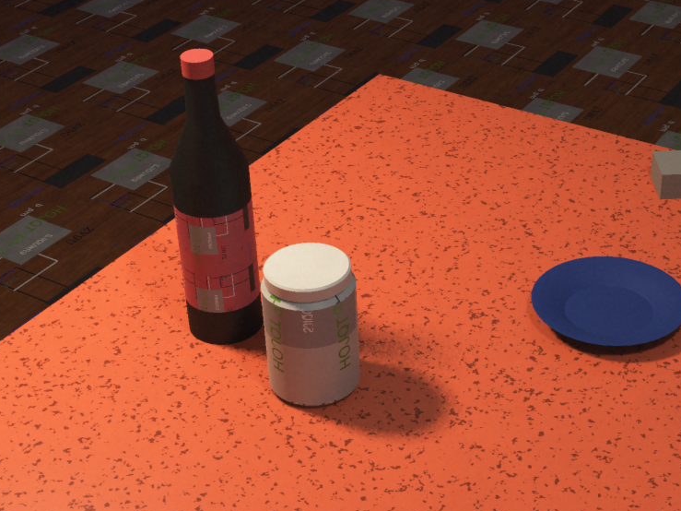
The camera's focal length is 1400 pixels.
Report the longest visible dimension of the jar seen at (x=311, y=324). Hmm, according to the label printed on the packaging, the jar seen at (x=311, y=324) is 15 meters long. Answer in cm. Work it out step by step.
15 meters can't be right, so I'll go by the picture.
Depth ≈ 131.6 cm
Opposite edges: (304, 242), (319, 405)
Apparent span = √((319 - 304)² + (405 - 242)²) = 164 px
Real span = depth × apparent span / focal length = 131.6 × 164 / 1400 = 15.4 cm
